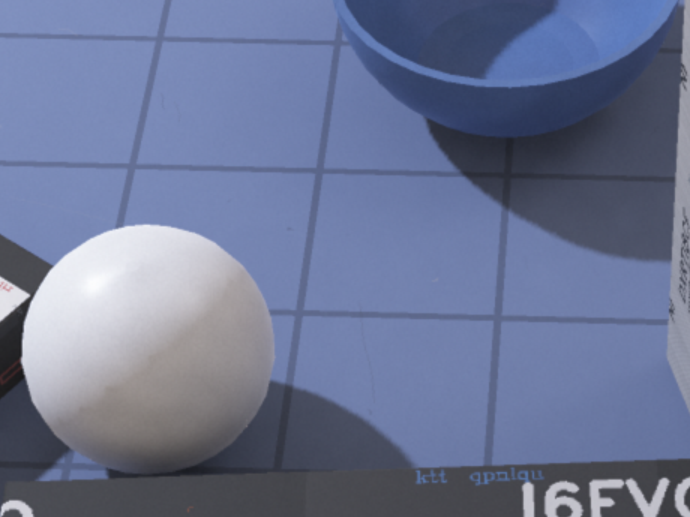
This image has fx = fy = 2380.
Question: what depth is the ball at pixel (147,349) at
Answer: 0.611 m

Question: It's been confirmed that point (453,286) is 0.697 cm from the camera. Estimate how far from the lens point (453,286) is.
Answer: I think there's been a mix-up: it looks like 0.697 m, not 0.697 cm.

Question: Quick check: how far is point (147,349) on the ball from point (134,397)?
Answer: 0.013 m

